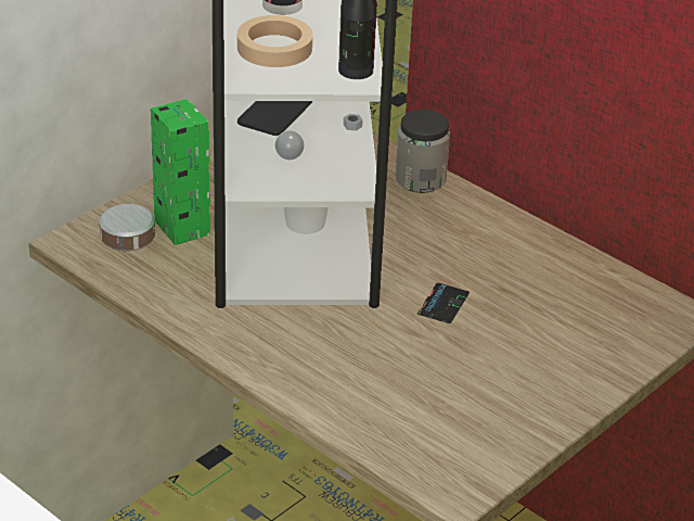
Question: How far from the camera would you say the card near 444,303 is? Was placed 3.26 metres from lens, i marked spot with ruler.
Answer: 3.26 metres.

